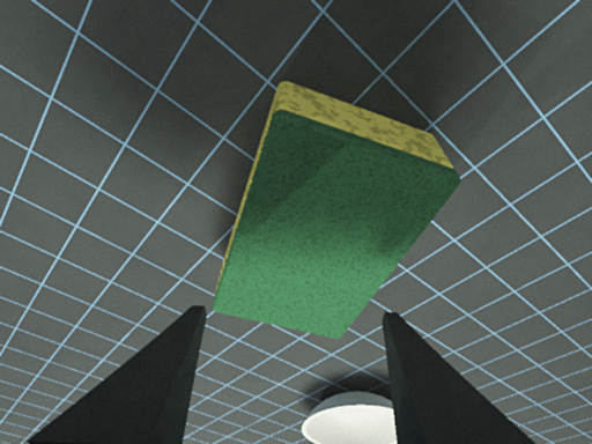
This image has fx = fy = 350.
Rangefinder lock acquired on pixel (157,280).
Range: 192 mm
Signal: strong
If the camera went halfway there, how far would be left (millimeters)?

96 mm.

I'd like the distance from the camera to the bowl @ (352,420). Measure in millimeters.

292 mm.

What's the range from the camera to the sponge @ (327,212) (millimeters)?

119 mm.

